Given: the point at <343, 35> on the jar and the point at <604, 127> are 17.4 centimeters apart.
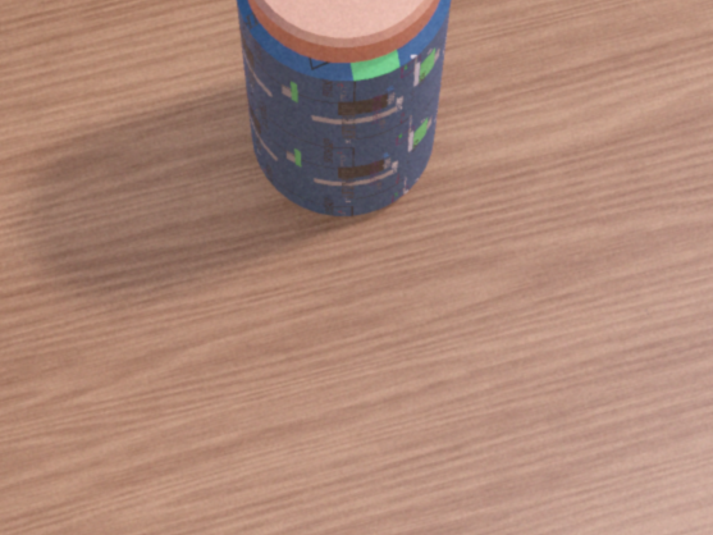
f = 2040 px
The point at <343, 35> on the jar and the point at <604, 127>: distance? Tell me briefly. It's 17.4 centimeters, as stated.
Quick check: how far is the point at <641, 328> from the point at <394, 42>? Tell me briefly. Straight line: 16.8 centimeters.
